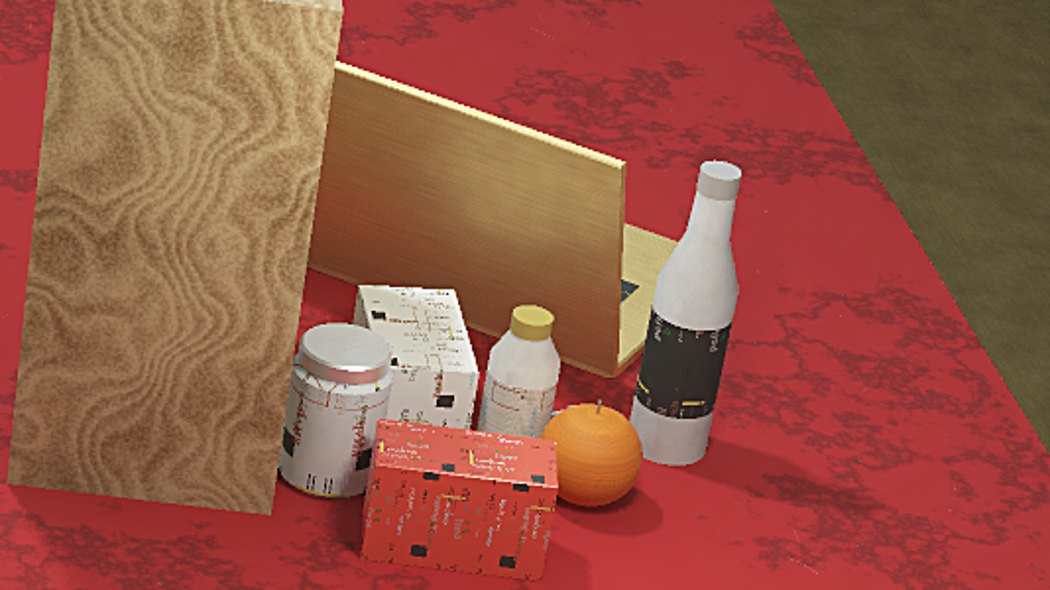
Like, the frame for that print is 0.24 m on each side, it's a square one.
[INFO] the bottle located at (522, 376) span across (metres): 0.05
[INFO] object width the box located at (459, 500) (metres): 0.13
